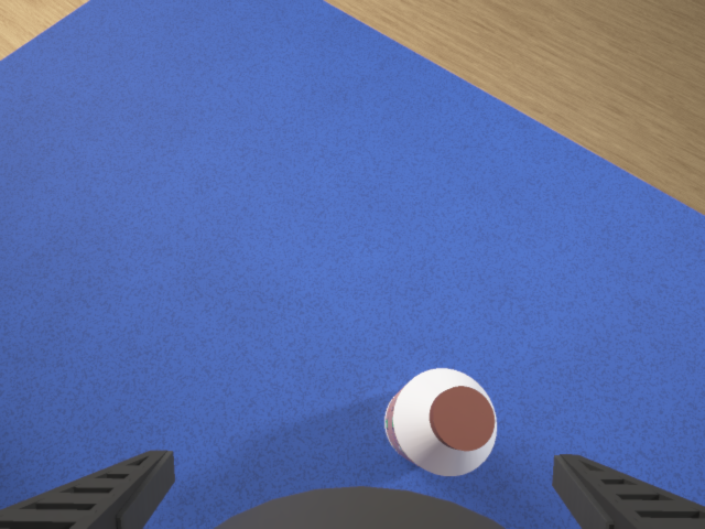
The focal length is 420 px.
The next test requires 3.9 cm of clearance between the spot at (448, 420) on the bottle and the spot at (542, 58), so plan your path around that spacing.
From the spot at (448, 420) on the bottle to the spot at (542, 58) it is 165.3 cm.
